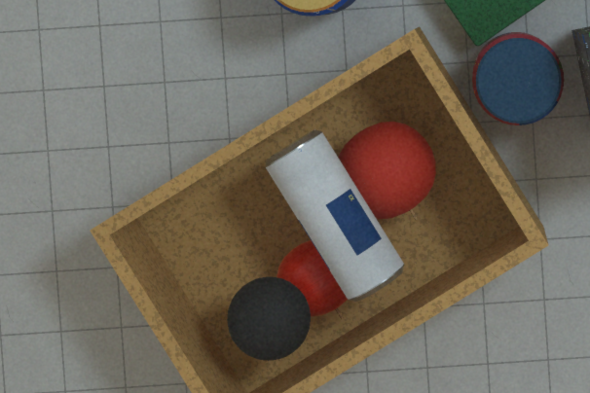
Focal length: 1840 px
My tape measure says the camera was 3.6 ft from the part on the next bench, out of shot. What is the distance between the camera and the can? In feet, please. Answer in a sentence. It's 4.8 ft away.
